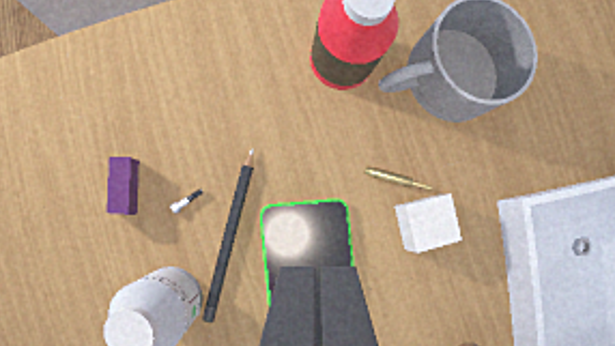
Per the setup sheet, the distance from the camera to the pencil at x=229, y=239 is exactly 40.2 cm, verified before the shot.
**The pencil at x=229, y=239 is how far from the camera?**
40.2 cm, going by the figure you gave.

